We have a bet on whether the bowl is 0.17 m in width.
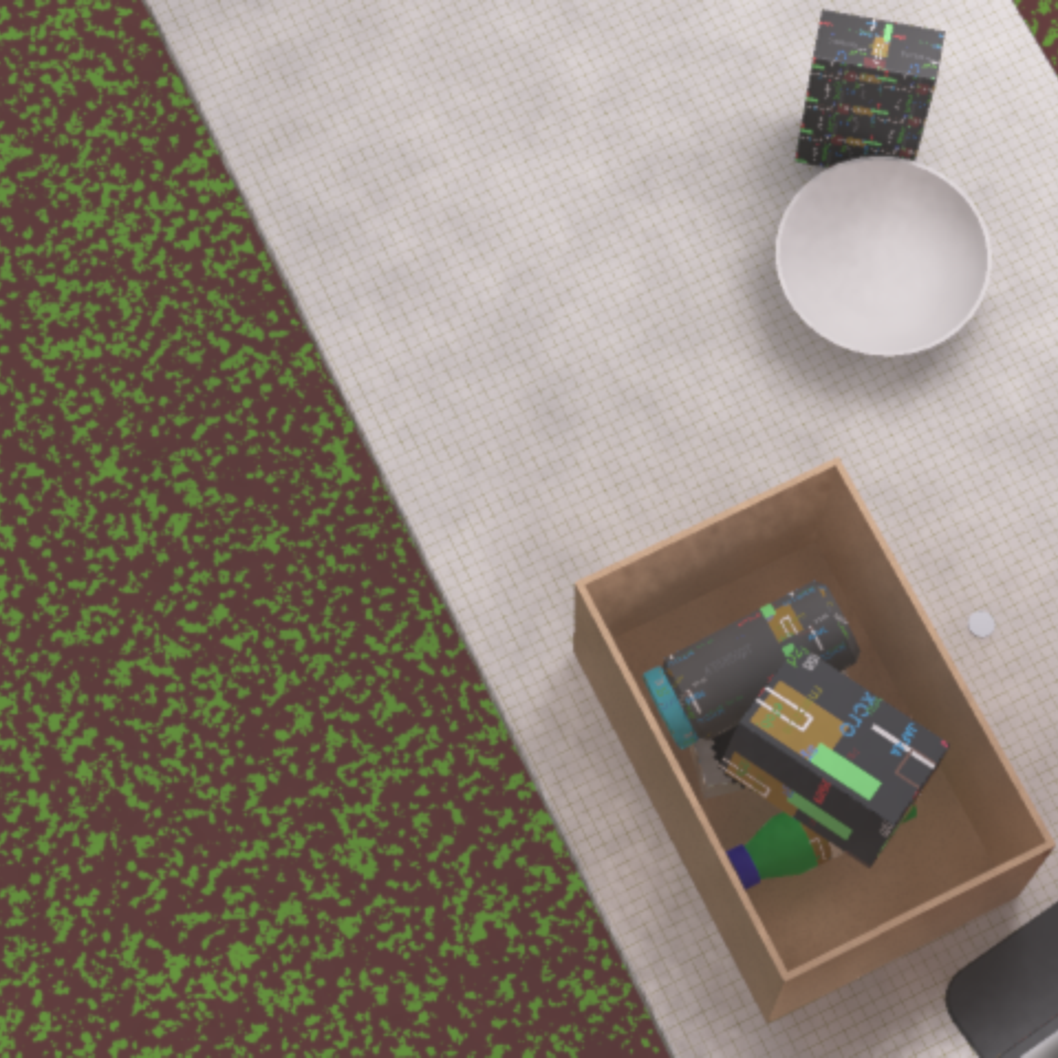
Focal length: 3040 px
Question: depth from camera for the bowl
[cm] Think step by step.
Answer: Physical size ≈ 15.8 cm
Edges: (776, 255), (990, 255)
Size in pixels = 990 - 776 = 214 px
Depth = focal length · physical size / size in pixels = 3040 · 15.8 / 214 = 224.4 cm
